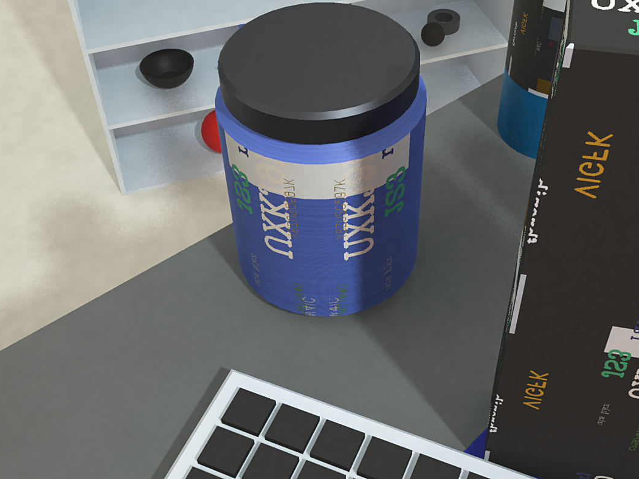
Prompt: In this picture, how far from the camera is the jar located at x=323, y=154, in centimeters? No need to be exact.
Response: The camera is 31 centimeters from the jar located at x=323, y=154.

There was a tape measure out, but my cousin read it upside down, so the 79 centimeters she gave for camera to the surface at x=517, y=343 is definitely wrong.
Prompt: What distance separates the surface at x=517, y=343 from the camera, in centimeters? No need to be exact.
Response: 27 centimeters, roughly.

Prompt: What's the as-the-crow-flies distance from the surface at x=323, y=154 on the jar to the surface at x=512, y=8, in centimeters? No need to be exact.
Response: I get 125 centimeters.

